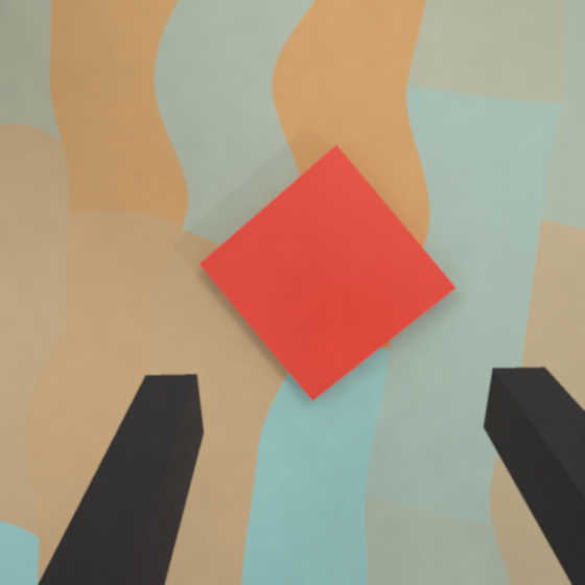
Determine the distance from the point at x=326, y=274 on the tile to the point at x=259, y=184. 4.7 centimeters
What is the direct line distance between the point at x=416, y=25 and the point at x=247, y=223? 10.2 centimeters
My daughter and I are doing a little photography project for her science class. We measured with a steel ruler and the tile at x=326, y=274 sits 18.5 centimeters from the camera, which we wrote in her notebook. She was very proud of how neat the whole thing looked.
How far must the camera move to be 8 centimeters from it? 10.5 centimeters
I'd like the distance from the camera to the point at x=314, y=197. 18.3 centimeters
